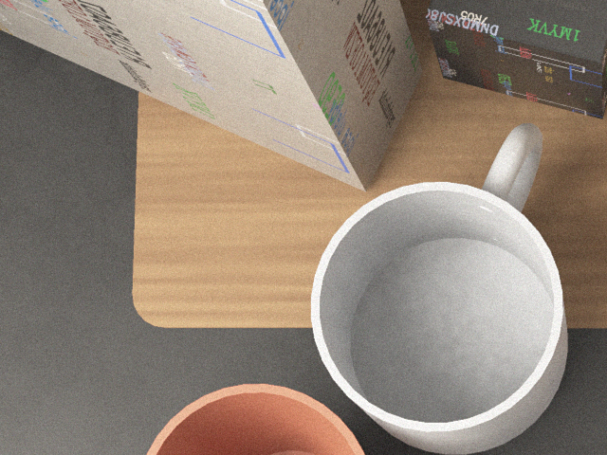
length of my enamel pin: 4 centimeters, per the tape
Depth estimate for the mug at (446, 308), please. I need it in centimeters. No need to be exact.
About 91 centimeters
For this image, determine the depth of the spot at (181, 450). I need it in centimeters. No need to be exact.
About 83 centimeters
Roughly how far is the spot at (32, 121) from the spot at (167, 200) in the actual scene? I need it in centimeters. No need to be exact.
About 7 centimeters
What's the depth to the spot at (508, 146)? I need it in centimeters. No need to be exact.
About 83 centimeters
